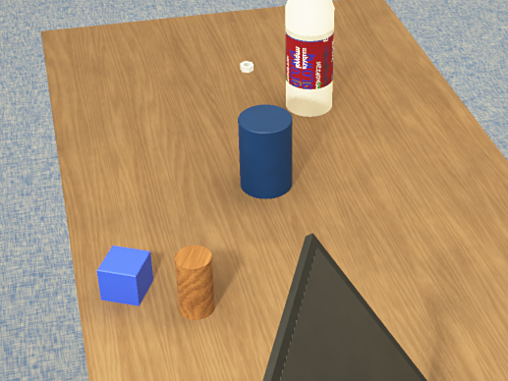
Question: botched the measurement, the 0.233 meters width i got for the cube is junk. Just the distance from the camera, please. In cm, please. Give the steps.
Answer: Actual size ≈ 5.6 cm
Edge pixels: (97, 271), (152, 280)
Apparent size = sqrt((152 - 97)^2 + (280 - 271)^2) = 56 px
Focal length ≈ 1020 px
Distance = focal length * actual size / apparent size = 1020 * 5.6 / 56 = 102.0 cm
